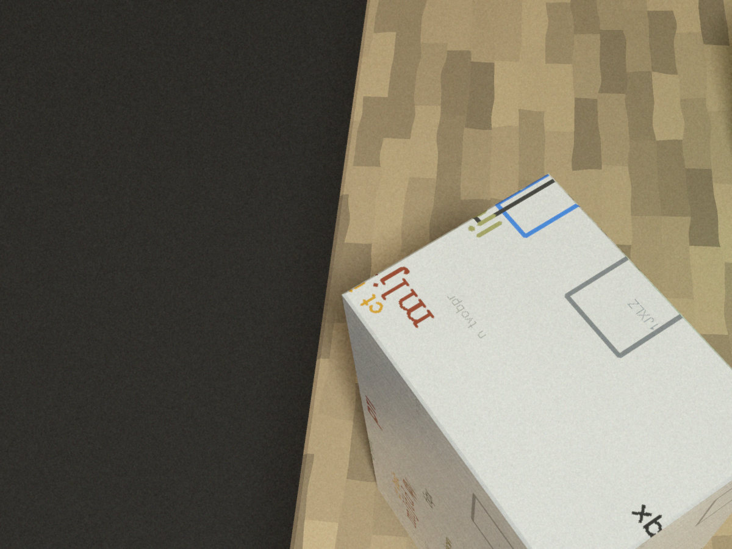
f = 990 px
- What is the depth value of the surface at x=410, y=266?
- About 26.5 cm
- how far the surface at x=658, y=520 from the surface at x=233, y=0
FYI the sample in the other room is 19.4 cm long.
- About 139.1 cm
